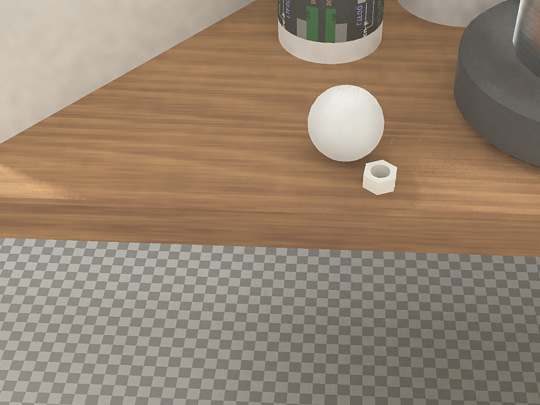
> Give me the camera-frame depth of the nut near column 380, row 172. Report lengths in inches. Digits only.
17
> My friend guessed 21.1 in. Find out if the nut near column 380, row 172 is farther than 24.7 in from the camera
No.
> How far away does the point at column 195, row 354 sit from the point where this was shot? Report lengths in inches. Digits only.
48.8
